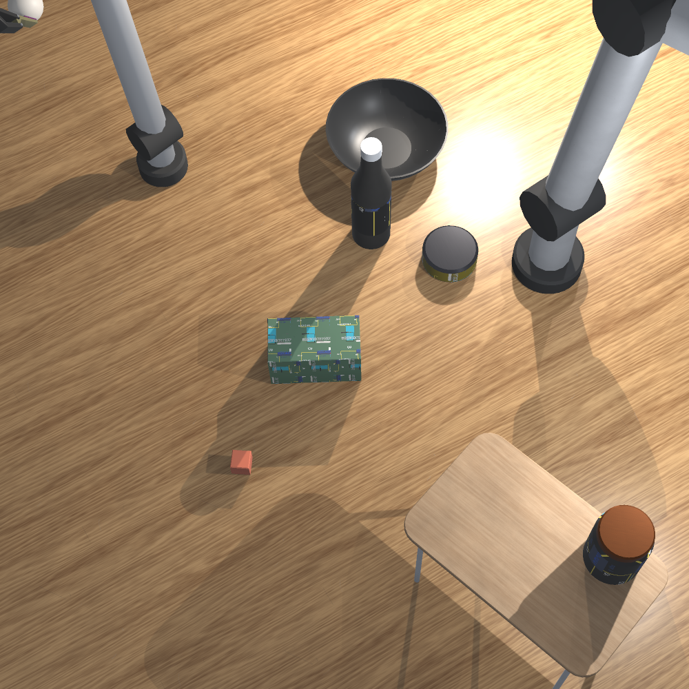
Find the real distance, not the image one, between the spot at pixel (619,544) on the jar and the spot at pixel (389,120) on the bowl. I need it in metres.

0.9 meters

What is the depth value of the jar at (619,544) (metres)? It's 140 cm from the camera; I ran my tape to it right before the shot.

1.4 meters

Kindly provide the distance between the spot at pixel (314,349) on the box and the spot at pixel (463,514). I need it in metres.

0.38 meters

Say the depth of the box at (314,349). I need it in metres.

1.79 meters

